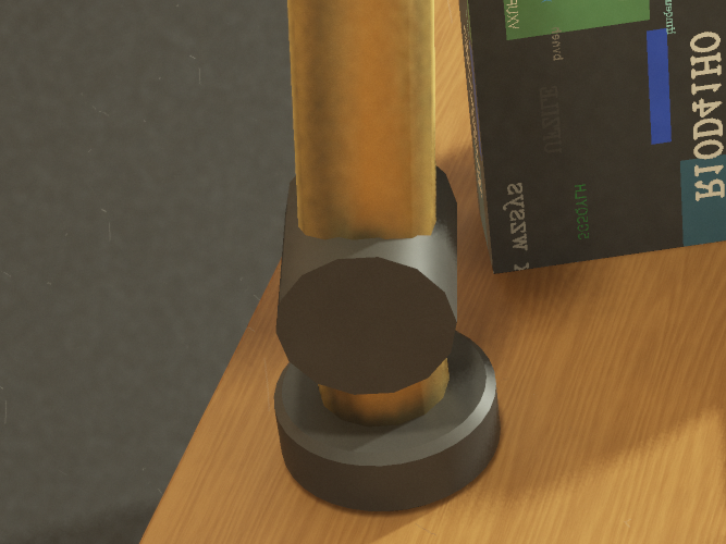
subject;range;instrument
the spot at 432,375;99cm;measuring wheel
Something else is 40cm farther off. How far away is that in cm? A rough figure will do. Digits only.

139

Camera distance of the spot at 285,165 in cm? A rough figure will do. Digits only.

209

